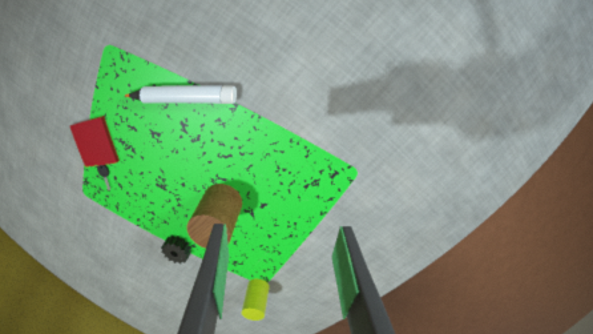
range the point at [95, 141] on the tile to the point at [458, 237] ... 487 mm
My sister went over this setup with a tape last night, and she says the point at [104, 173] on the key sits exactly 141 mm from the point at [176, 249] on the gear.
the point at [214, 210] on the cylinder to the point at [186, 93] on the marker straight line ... 117 mm
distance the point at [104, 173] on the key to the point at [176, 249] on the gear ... 141 mm
